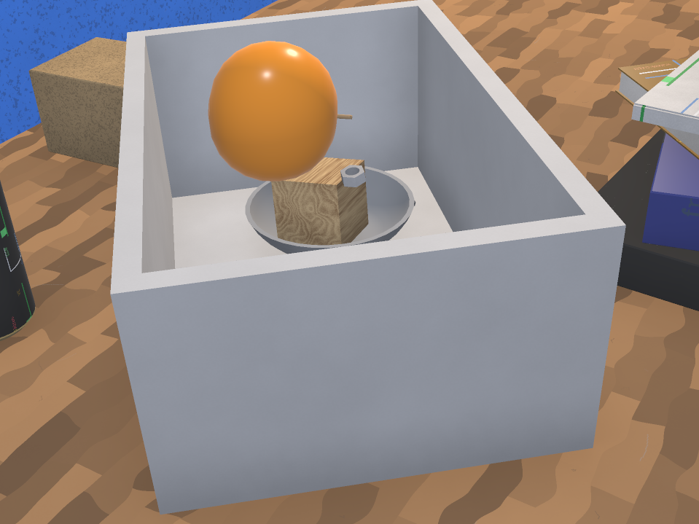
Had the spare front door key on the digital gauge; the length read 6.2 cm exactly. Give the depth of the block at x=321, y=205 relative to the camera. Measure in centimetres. 53.9 cm.
